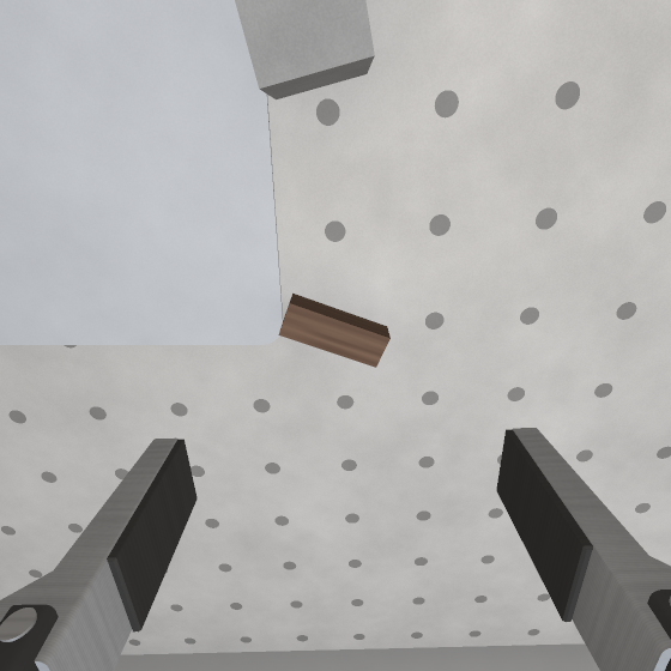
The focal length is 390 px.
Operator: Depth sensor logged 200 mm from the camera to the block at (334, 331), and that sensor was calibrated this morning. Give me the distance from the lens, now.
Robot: 200 mm
